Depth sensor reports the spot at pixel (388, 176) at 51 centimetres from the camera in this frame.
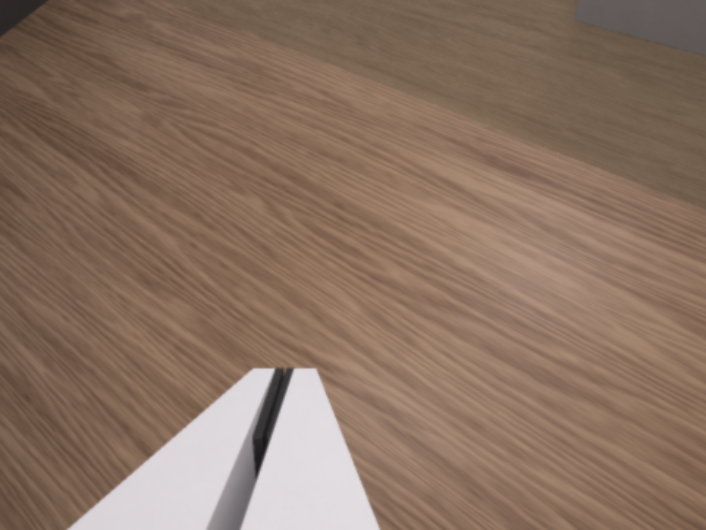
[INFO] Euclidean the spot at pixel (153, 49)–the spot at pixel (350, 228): 44 centimetres
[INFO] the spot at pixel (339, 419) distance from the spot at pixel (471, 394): 11 centimetres
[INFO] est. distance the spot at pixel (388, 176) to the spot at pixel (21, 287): 42 centimetres
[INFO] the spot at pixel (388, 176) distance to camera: 51 centimetres
